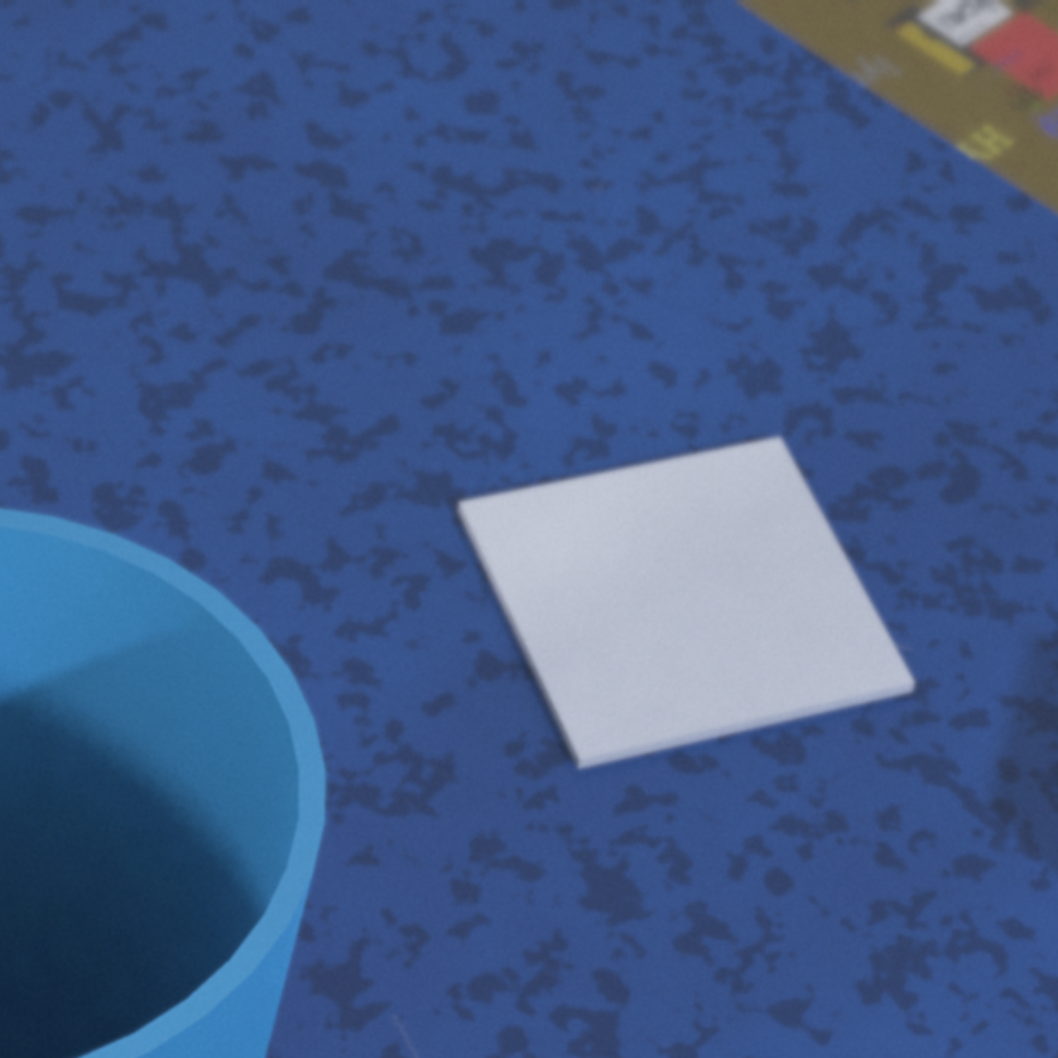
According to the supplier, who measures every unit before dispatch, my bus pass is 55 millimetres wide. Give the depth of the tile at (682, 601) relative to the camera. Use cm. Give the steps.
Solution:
Real size ≈ 5.7 cm
Edge pixels: (517, 635), (847, 559)
Apparent size = √((847 − 517)² + (635 − 559)²) = 339 px
Focal length ≈ 3750 px
Distance from the camera = focal length × real size ÷ apparent size = 3750 × 5.7 ÷ 339 = 63.1 cm
